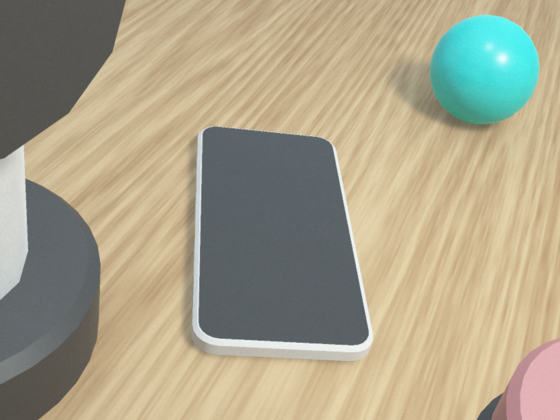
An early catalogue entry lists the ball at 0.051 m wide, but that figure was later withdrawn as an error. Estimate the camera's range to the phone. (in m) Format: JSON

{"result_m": 0.335}

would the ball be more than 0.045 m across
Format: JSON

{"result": true}

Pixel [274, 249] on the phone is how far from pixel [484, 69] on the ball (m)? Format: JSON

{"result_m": 0.165}

